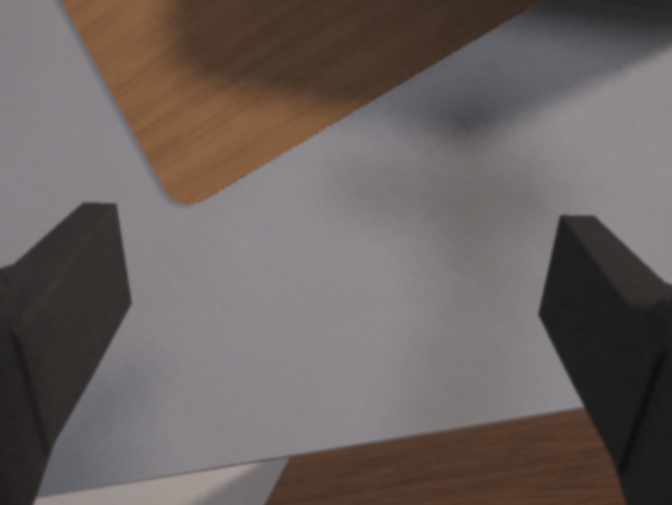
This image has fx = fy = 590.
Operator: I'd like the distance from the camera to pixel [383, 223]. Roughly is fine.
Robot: around 0.21 m
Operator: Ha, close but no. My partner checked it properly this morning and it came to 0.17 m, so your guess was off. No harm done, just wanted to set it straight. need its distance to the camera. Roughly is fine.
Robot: 0.17 m
